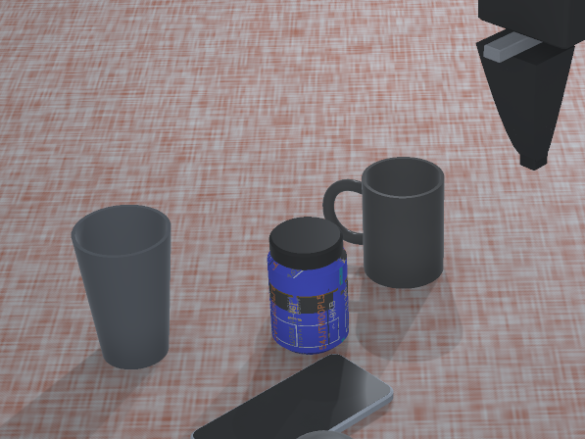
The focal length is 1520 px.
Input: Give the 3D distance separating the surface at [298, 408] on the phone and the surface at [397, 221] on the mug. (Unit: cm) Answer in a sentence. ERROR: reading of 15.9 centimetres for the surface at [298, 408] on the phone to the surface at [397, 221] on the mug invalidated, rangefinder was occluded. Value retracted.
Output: That's roughly 19 centimetres.
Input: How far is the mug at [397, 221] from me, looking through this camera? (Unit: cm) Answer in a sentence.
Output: The camera is 122 centimetres from the mug at [397, 221].
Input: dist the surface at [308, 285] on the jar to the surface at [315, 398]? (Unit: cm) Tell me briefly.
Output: Somewhere around 8.4 centimetres.
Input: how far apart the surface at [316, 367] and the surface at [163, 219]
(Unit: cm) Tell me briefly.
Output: About 16.1 centimetres.
